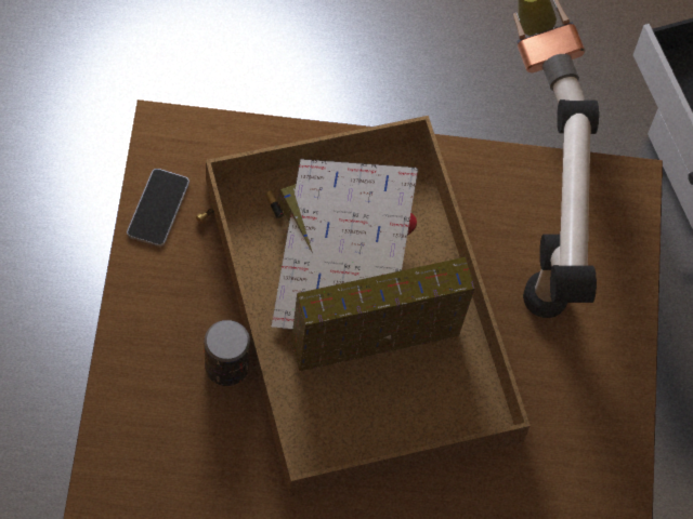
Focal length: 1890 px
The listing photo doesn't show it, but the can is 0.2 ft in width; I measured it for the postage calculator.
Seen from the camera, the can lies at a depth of 8.7 ft.
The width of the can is 0.2 ft.
